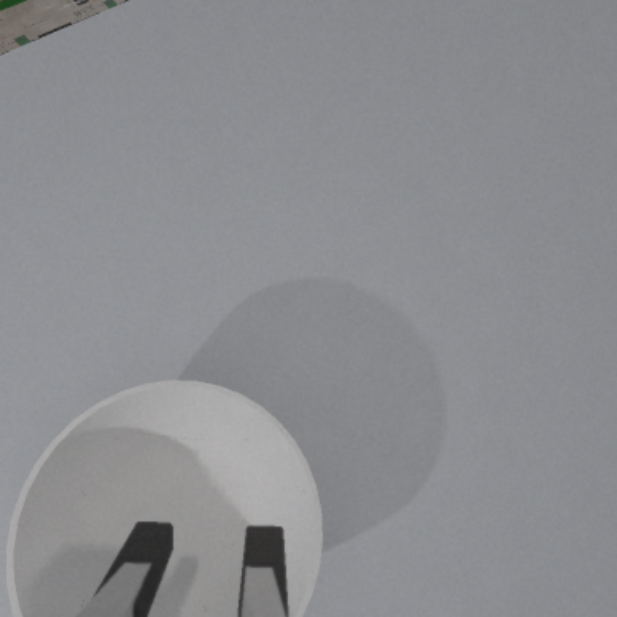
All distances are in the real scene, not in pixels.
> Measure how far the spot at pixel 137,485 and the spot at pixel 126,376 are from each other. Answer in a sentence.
A string stretched from the spot at pixel 137,485 to the spot at pixel 126,376 would measure 6.5 cm.
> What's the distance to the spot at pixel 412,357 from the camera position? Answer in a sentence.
The camera depth at the spot at pixel 412,357 is 27.3 cm.
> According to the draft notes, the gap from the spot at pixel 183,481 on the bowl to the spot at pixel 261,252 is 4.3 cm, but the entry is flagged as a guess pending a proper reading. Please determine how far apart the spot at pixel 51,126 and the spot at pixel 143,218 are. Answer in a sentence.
The Euclidean distance from the spot at pixel 51,126 to the spot at pixel 143,218 measures 10 cm.
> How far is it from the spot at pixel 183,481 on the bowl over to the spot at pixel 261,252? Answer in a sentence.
The straight-line distance between the spot at pixel 183,481 on the bowl and the spot at pixel 261,252 is 16.2 cm.
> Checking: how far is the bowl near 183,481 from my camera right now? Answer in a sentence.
Measured from the camera, the bowl near 183,481 is 19.8 cm away.
